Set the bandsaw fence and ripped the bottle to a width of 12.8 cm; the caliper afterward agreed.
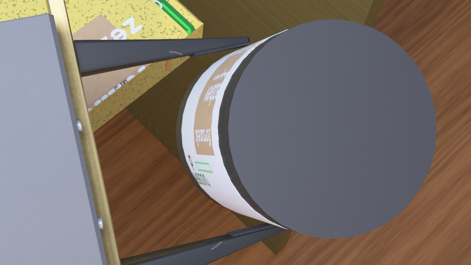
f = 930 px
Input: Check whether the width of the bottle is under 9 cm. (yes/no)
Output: No.
